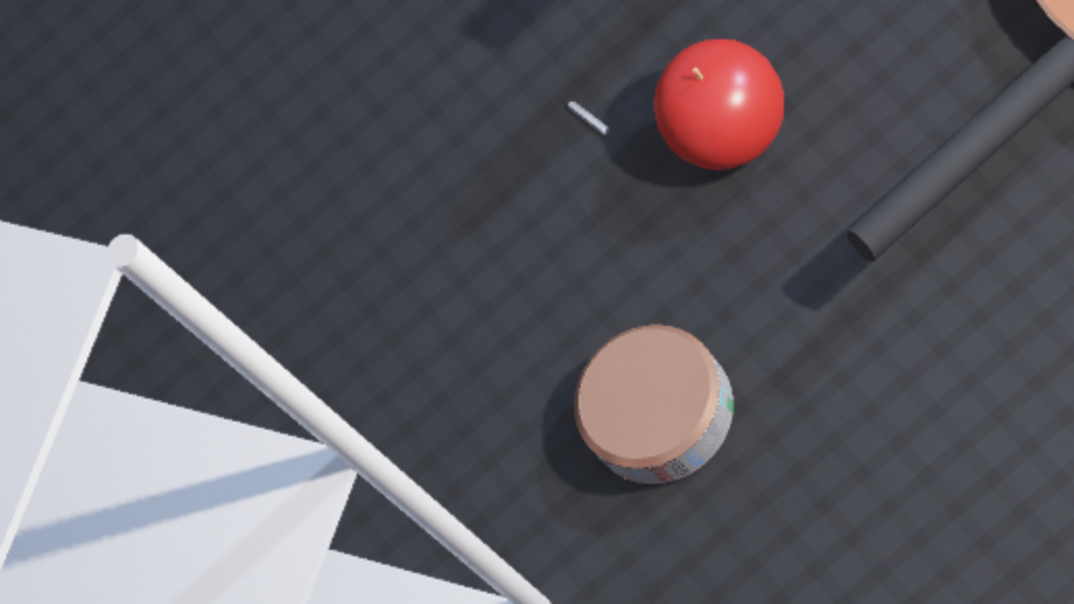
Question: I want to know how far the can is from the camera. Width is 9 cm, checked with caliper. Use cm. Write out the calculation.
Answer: Actual size ≈ 9.0 cm (given)
Edges: (599, 348), (707, 457)
Size in the image = sqrt((707 - 599)^2 + (457 - 348)^2) = 153 px
Focal length ≈ 3220 px
Distance = focal length * actual size / size in the image = 3220 * 9.0 / 153 = 189.4 cm
